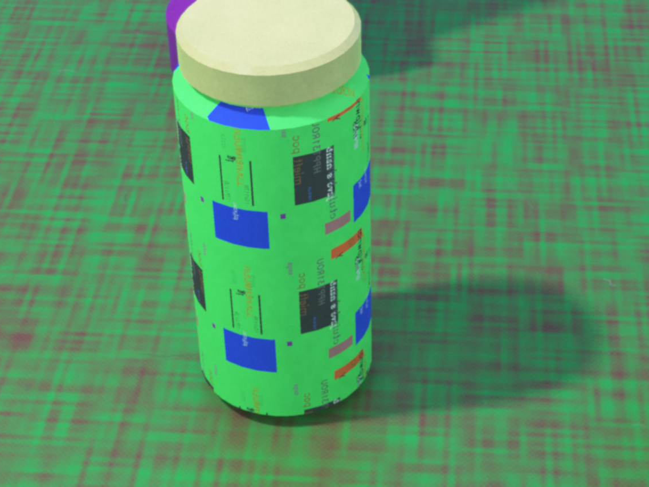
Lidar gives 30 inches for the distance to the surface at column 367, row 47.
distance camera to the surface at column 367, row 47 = 30 inches
